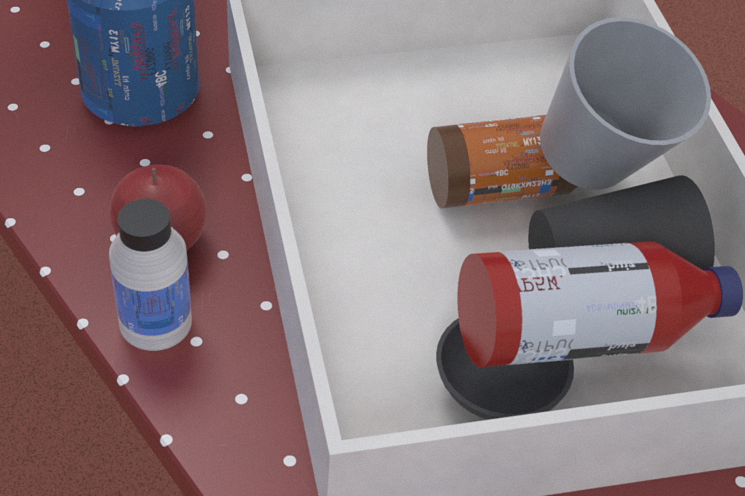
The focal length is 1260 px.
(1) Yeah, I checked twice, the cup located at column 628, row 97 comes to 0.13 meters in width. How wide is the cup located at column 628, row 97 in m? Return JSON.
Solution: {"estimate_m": 0.13}
